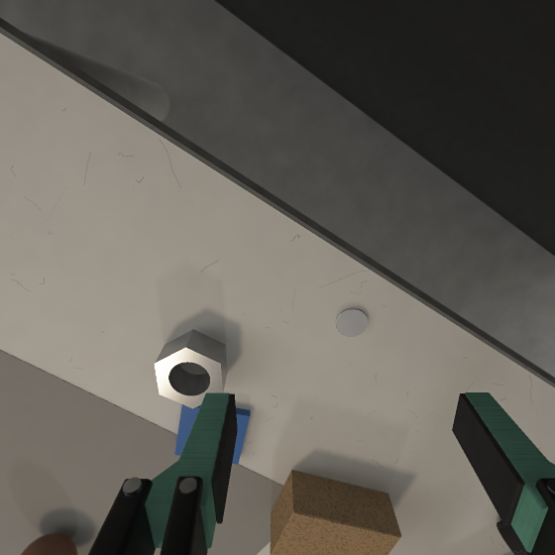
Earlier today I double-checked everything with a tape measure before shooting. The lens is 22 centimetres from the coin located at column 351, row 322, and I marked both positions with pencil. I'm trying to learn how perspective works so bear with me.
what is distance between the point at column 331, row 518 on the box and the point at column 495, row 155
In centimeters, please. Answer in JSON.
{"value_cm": 55.2}
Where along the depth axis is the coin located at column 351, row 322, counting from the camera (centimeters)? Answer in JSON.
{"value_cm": 22}
